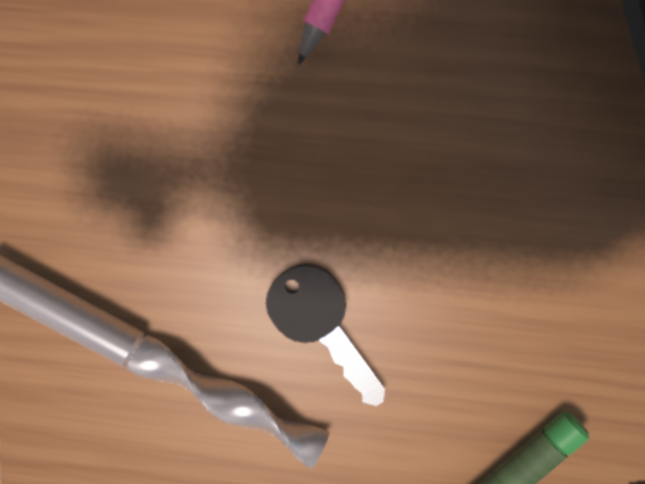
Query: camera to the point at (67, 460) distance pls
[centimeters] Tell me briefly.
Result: The depth of the point at (67, 460) is 18.8cm.
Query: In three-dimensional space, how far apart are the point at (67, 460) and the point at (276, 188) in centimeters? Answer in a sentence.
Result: A string stretched from the point at (67, 460) to the point at (276, 188) would measure 11cm.
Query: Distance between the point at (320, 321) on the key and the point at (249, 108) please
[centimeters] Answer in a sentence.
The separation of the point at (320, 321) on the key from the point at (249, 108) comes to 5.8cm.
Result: As the crow flies, the point at (320, 321) on the key to the point at (249, 108) is 5.8cm.
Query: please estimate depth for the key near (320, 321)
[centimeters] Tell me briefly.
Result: The key near (320, 321) sits 15.9cm from the camera.
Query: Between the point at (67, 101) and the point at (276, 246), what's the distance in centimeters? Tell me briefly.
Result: The point at (67, 101) and the point at (276, 246) are 6.6cm apart.
